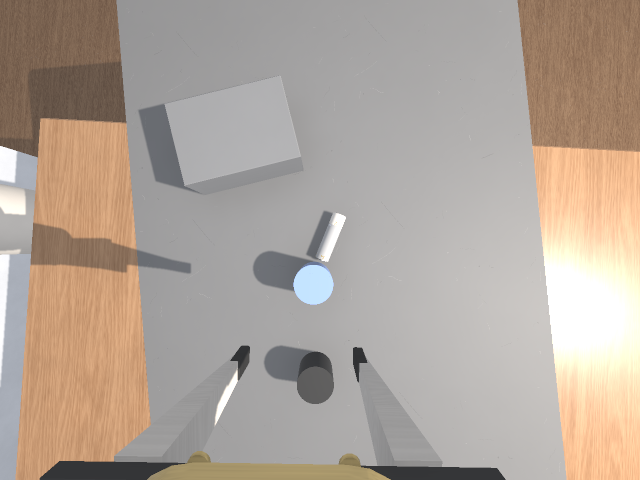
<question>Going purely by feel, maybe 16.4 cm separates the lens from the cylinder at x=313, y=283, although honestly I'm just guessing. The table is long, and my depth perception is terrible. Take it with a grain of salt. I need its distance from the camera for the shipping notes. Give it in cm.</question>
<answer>~25.4 cm.</answer>
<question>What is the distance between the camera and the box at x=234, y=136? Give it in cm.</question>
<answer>~25.3 cm.</answer>
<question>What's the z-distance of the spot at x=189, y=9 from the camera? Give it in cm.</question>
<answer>~30.4 cm.</answer>
